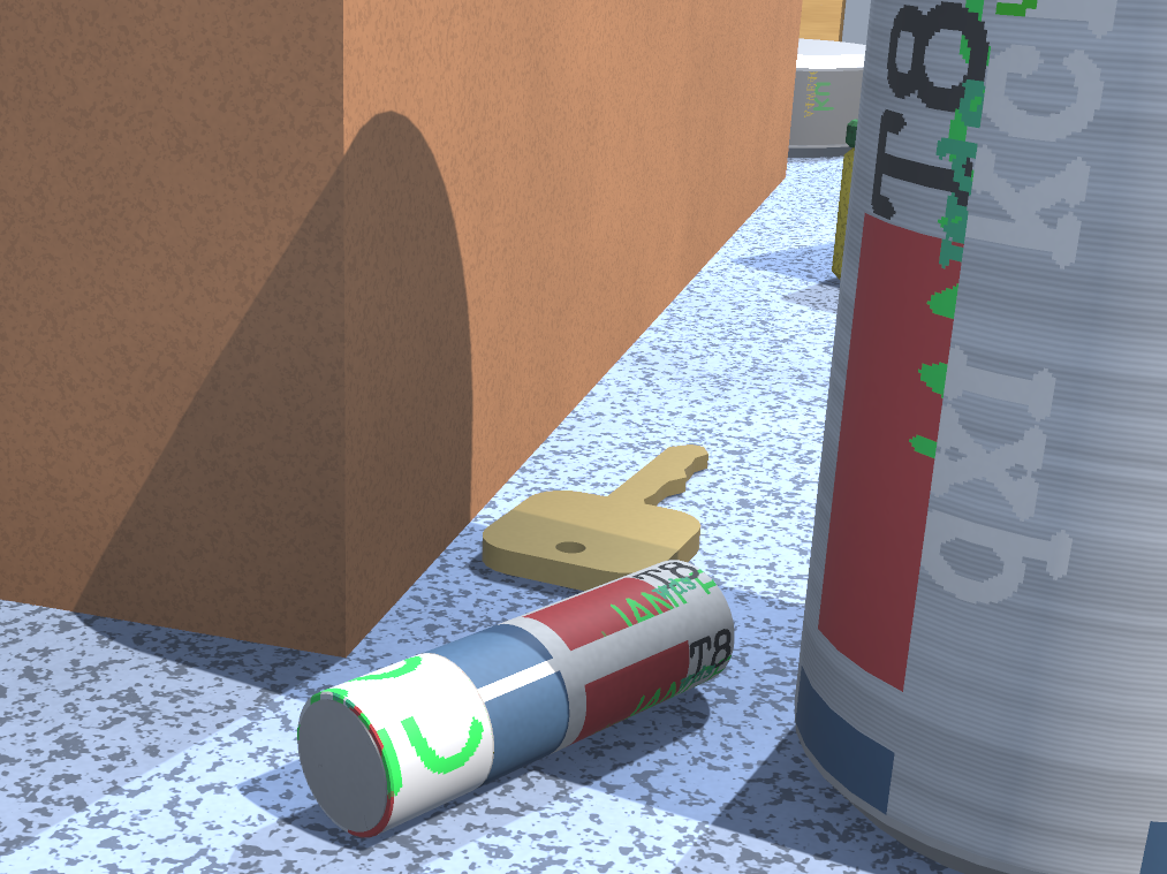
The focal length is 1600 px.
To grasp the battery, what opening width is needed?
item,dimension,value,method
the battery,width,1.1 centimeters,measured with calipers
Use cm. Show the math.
Actual span ≈ 1.1 cm (from the question)
No estimate is needed, so the answer is 1.1 cm.
